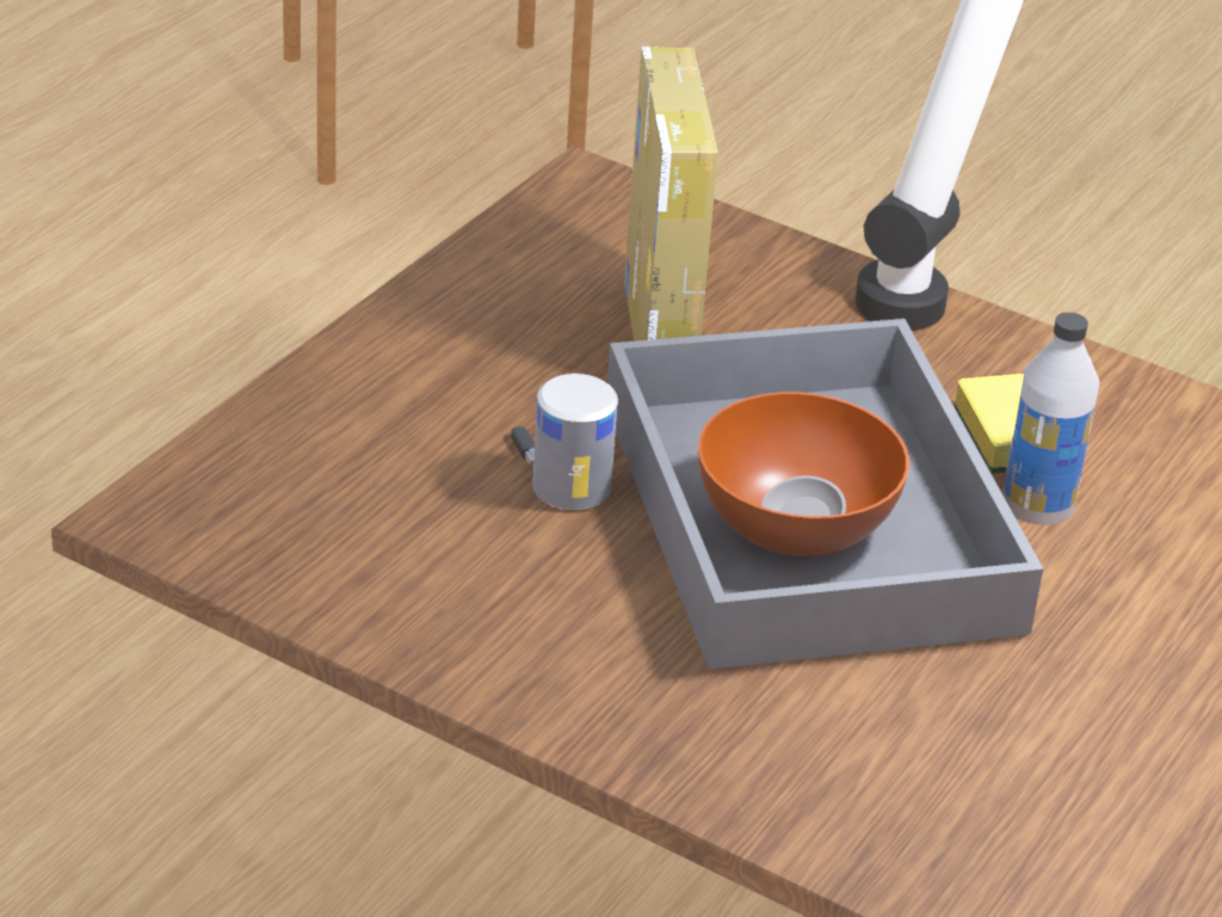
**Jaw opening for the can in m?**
~0.07 metres.

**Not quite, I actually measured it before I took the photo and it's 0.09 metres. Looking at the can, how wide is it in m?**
0.09 metres.

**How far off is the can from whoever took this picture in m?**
~3.26 metres.

